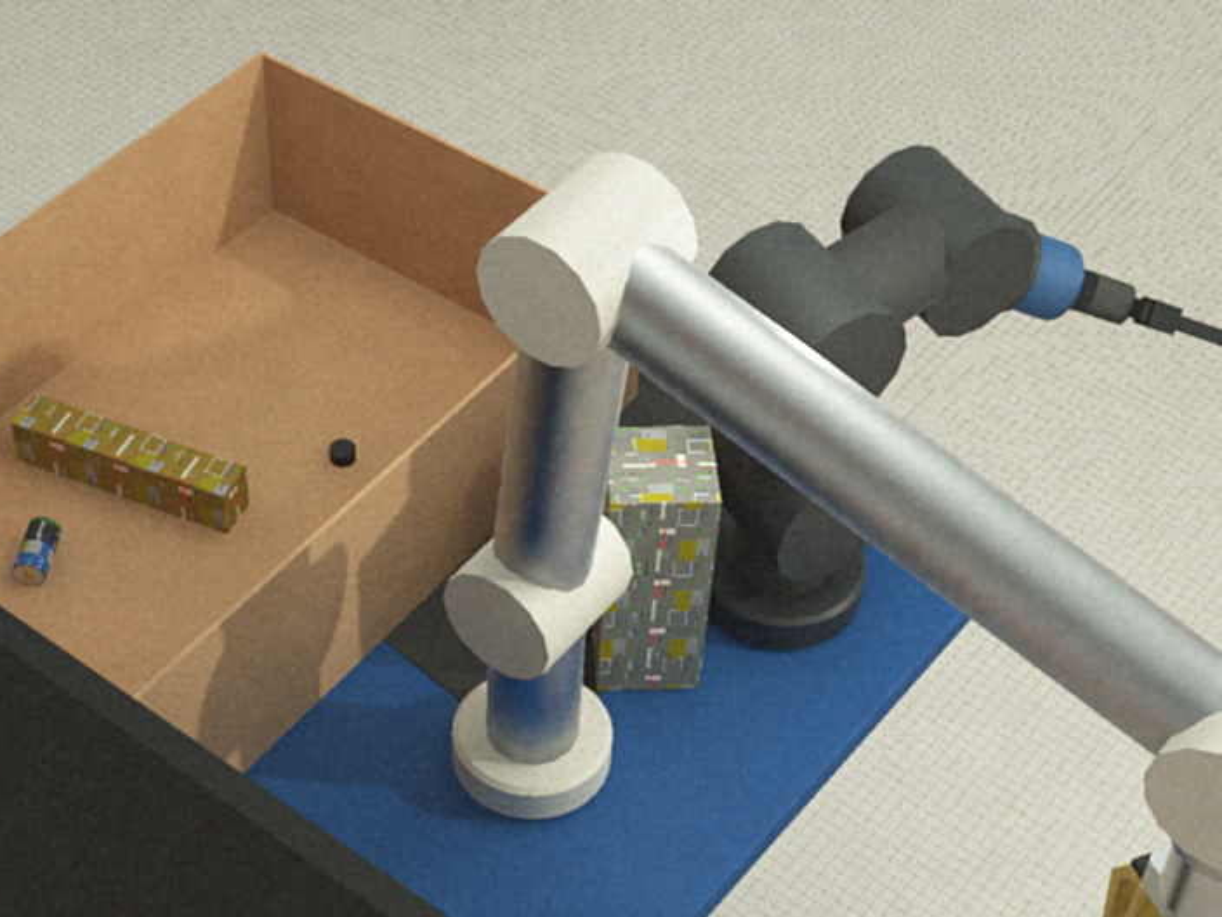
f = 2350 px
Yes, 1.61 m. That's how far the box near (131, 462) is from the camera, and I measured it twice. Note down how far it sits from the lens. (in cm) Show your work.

Depth ≈ 161.0 cm (given)
Answer: 161.0 cm
